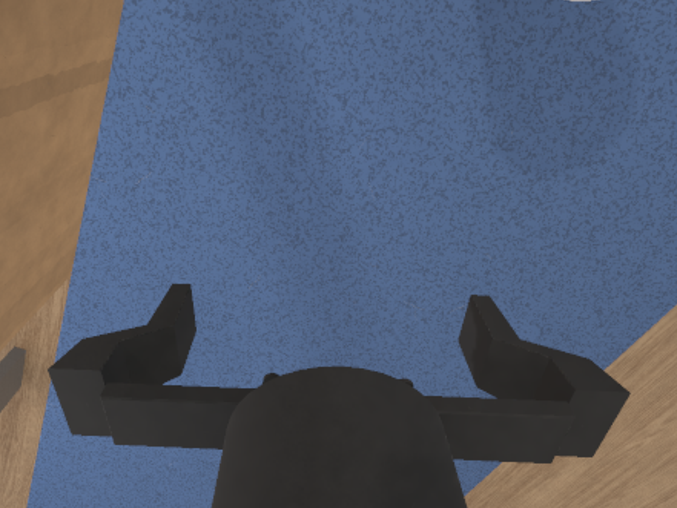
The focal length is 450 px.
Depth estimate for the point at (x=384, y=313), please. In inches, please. 17.2 in.
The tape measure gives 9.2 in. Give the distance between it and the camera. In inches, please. 9.2 in.
